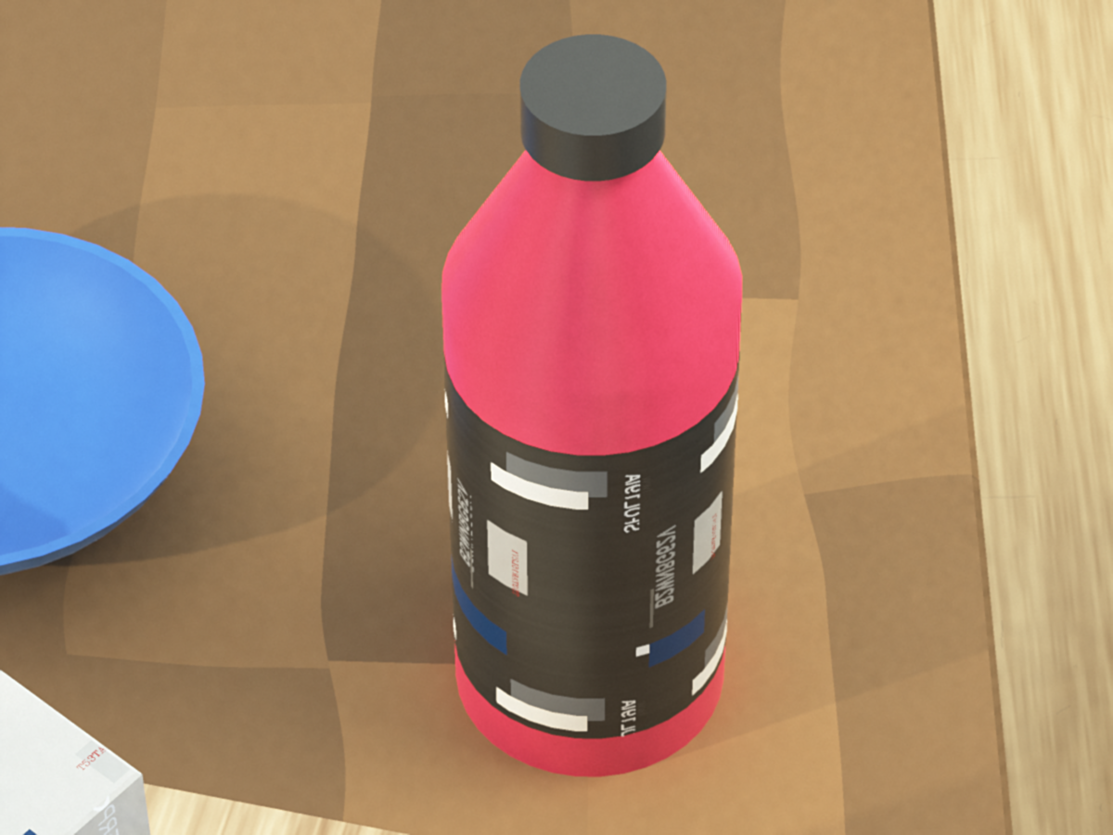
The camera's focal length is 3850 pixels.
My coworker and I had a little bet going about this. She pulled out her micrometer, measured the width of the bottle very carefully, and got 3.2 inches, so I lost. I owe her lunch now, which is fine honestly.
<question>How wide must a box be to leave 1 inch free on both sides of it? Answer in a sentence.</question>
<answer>Going by the figure you gave, it's 5.2 inches.</answer>
